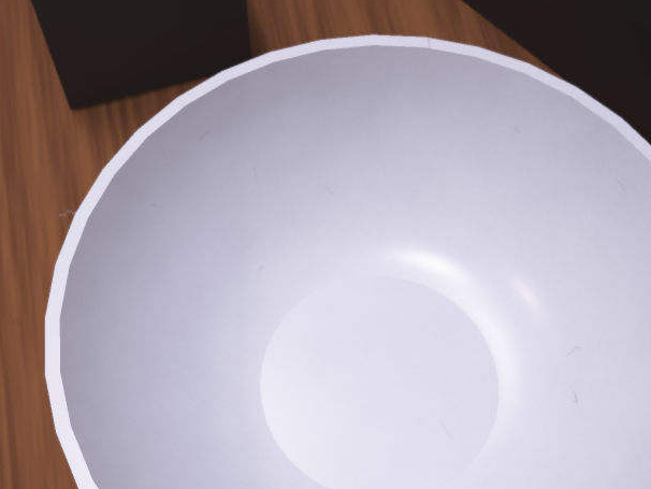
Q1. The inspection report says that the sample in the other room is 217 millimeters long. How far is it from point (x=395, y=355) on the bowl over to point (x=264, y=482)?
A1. 45 millimeters

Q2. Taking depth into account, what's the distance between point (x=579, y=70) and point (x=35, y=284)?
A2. 159 millimeters

